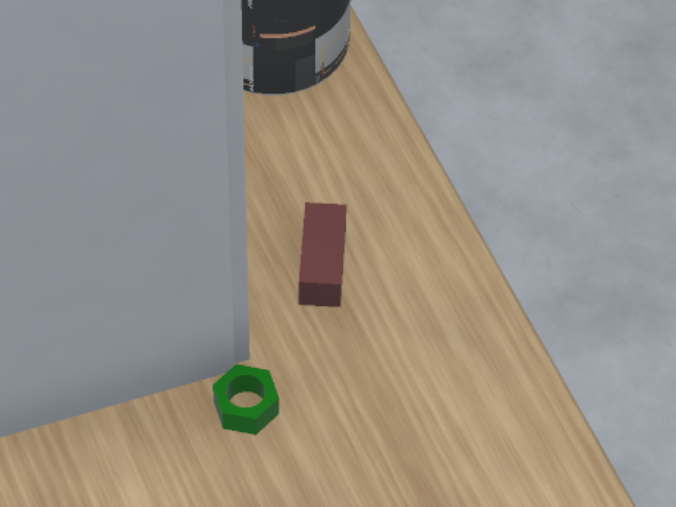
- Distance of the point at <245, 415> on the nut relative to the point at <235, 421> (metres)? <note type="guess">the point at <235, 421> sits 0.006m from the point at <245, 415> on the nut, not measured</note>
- 0.007m
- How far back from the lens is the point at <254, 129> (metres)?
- 1.242m
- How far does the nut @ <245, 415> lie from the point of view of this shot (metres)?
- 1.134m
